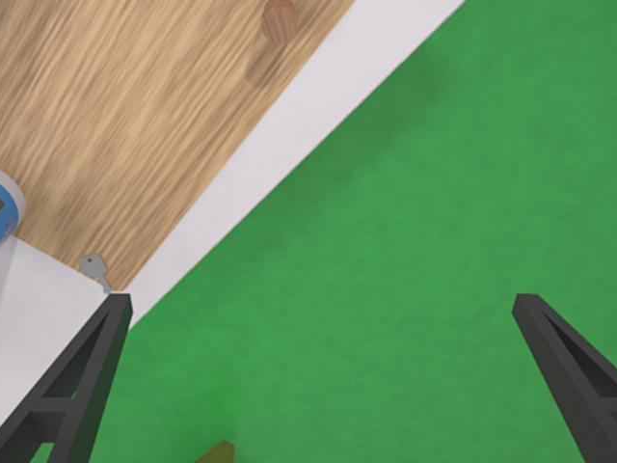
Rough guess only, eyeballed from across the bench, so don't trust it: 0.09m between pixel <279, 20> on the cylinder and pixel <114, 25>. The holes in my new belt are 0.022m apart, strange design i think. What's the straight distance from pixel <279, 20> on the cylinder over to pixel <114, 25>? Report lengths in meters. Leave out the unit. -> 0.124
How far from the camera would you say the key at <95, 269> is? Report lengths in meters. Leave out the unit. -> 0.487
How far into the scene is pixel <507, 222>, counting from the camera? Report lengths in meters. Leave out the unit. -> 1.538
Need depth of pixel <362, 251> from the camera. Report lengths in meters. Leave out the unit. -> 1.568
